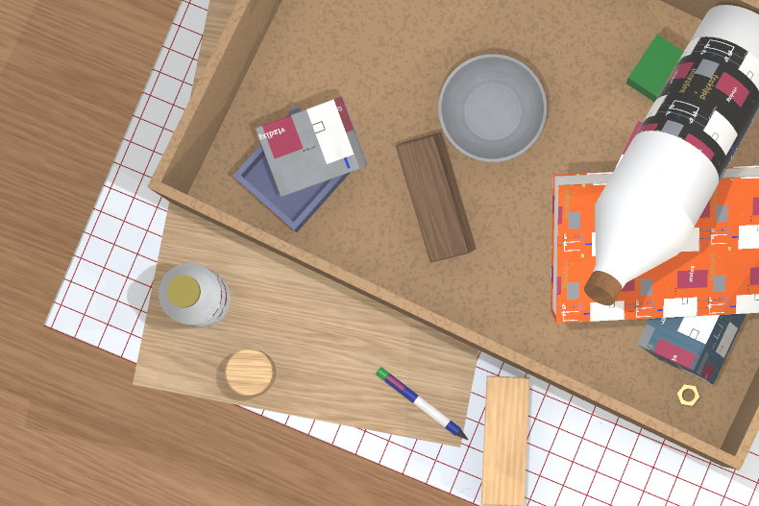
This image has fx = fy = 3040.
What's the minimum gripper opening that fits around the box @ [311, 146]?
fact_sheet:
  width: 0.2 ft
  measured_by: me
0.2 ft.
